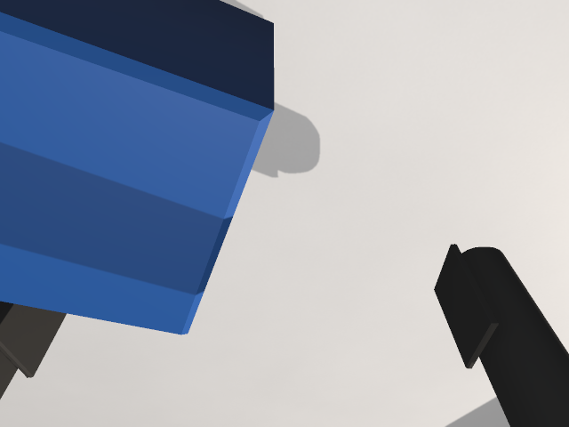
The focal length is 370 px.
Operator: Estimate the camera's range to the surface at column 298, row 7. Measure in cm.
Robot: 8.1
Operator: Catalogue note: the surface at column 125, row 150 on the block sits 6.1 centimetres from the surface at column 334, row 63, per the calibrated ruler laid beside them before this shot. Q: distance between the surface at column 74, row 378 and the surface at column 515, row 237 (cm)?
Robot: 20.6
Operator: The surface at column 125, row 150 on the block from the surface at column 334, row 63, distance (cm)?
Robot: 6.1
